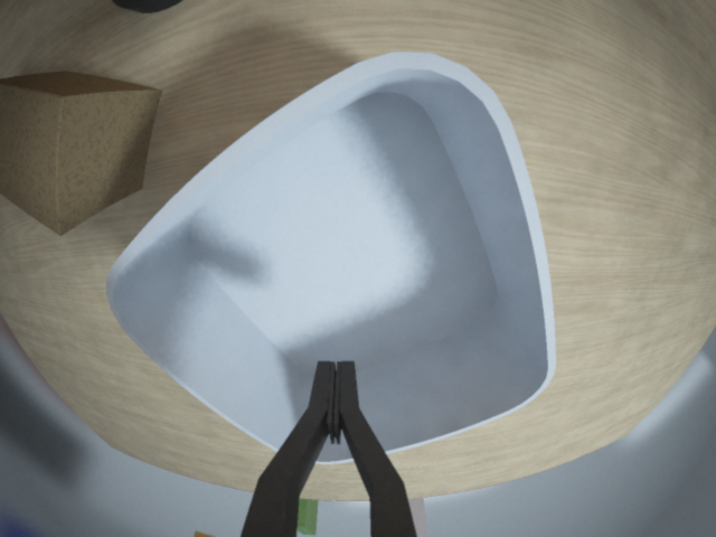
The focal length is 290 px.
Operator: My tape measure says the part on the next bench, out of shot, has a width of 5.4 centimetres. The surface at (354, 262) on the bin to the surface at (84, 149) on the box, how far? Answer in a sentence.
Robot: Between the surface at (354, 262) on the bin and the surface at (84, 149) on the box, the distance is 17.1 centimetres.
